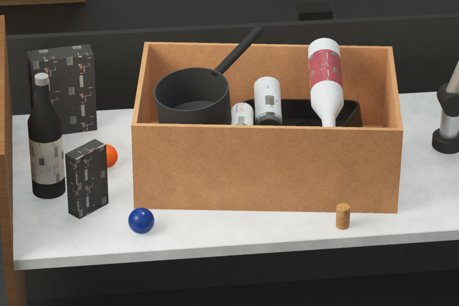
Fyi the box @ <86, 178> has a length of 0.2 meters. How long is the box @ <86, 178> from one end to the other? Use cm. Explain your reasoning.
Physical span = 20.0 cm (as stated)
Answer: 20.0 cm
